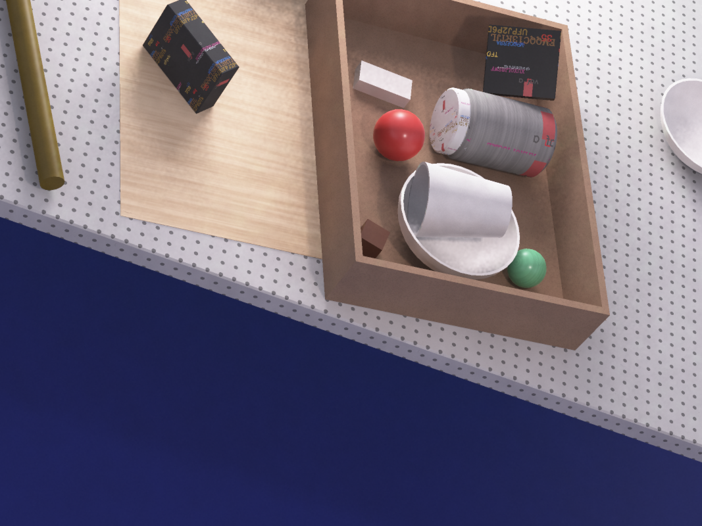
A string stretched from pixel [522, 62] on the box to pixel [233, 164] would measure 0.36 m.
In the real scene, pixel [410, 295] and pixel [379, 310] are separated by 0.04 m, point to point.
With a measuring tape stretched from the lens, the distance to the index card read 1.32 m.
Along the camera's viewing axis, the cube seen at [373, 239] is 2.53 m out.
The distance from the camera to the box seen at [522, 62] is 2.66 m.
